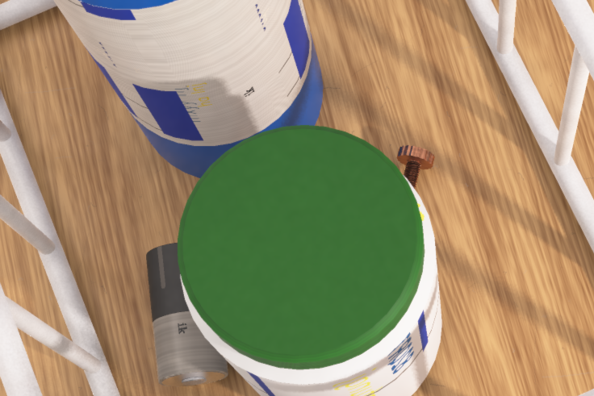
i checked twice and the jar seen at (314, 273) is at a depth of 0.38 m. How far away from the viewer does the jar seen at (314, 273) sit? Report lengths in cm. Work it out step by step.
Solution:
Distance from the camera = 38.0 cm (as stated)
There's nothing to calculate: the depth is 38.0 cm.
